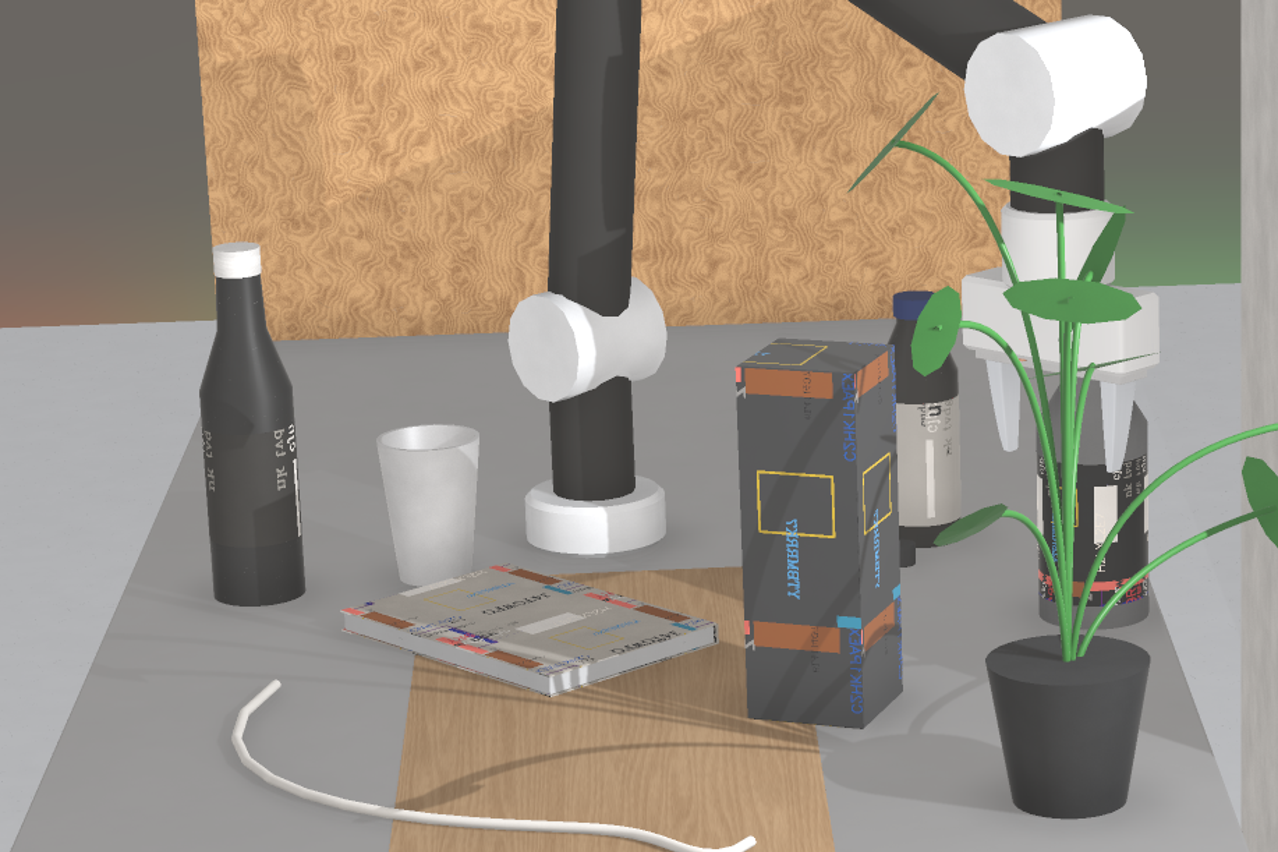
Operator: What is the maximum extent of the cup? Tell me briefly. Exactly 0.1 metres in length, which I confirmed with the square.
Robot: I'll go with the given 0.1 metres.
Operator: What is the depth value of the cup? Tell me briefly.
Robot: It's 2.57 metres away.
